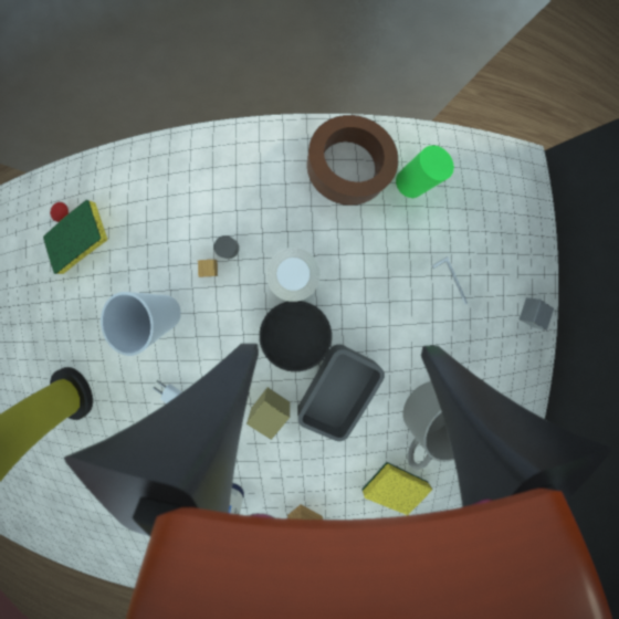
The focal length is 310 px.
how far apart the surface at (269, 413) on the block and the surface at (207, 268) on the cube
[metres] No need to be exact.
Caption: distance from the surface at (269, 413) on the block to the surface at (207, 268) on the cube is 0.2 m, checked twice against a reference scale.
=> 0.2 m
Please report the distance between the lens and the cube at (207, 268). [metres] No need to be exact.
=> 0.37 m
